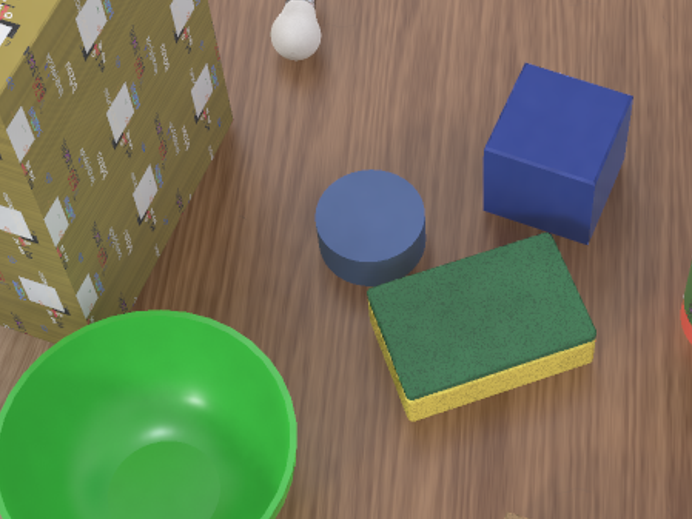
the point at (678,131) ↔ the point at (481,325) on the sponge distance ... 17.4 cm
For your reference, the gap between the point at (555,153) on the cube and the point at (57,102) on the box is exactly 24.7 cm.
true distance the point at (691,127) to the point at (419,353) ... 21.1 cm
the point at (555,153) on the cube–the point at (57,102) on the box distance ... 24.7 cm
